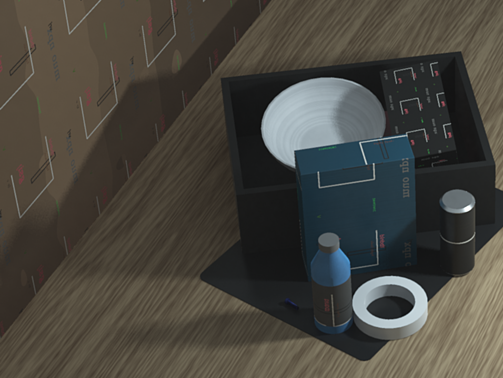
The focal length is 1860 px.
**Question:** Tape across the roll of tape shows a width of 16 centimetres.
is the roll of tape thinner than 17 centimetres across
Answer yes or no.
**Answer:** Yes.

